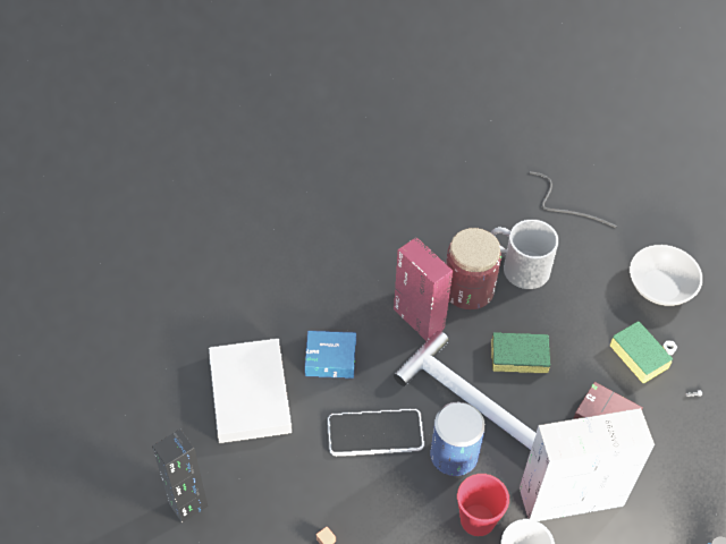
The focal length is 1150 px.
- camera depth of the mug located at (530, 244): 2 metres
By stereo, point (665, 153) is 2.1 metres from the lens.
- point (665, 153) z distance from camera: 2.1 metres
